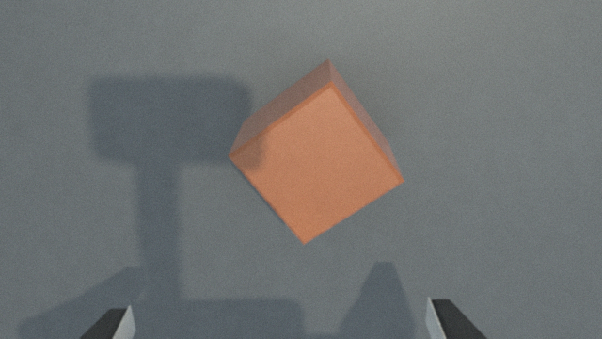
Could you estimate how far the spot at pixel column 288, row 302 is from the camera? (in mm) The camera depth at the spot at pixel column 288, row 302 is 232mm.
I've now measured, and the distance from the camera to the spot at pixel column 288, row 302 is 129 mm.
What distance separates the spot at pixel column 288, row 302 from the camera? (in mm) Measured from the camera, the spot at pixel column 288, row 302 is 129mm away.
